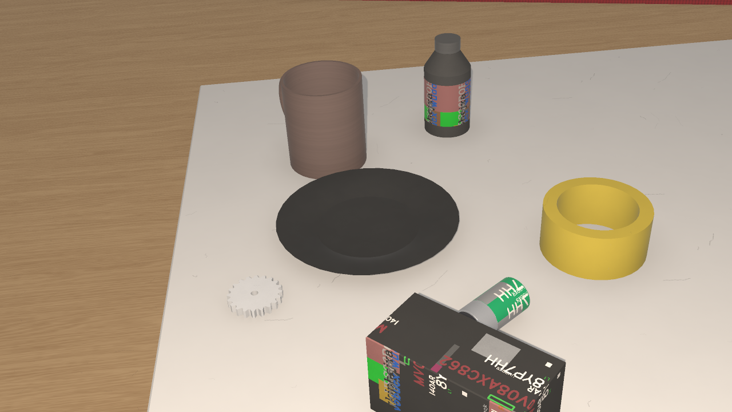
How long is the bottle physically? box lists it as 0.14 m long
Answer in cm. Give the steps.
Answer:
True span = 14.0 cm (as stated)
Answer: 14.0 cm
